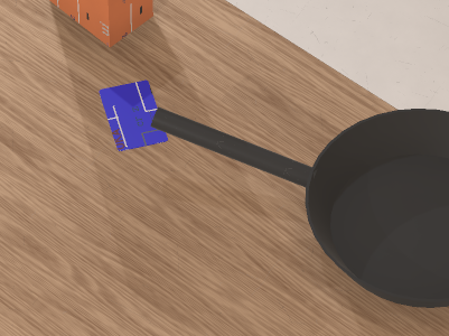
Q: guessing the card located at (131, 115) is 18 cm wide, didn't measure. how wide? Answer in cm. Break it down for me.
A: Distance from the camera ≈ 239.2 cm
Endpoints: (109, 123), (156, 107)
Span in the image = √((156 − 109)² + (123 − 107)²) = 50 px
Focal length ≈ 2290 px
Actual span = distance from the camera × span in the image / focal length = 239.2 × 50 / 2290 = 5.2 cm
